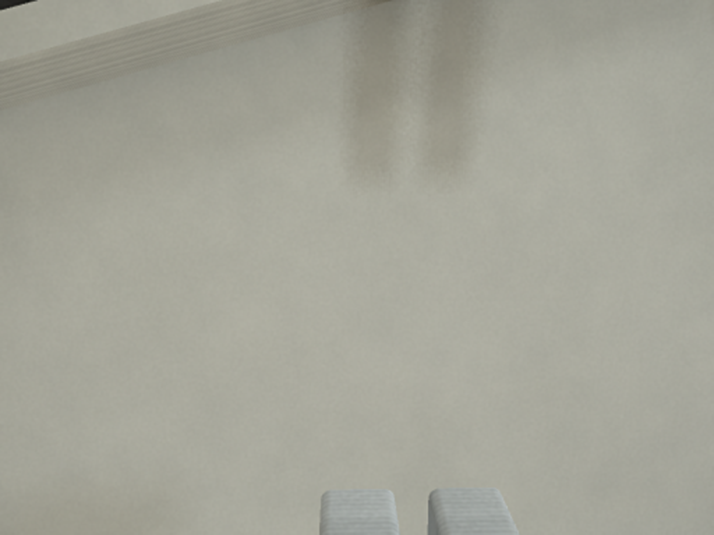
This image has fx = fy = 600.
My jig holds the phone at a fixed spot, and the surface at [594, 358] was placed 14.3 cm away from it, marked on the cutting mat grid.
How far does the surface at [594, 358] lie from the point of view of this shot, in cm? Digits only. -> 14.3
